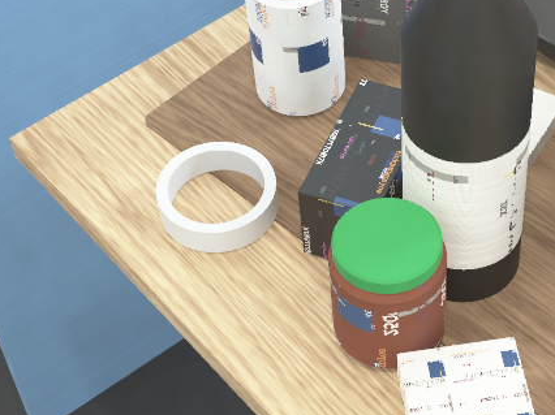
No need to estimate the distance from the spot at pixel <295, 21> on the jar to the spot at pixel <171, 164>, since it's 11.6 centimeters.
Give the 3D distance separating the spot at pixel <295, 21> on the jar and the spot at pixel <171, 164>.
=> 11.6 centimeters.
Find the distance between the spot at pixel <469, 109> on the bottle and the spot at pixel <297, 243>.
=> Roughly 19.5 centimeters.
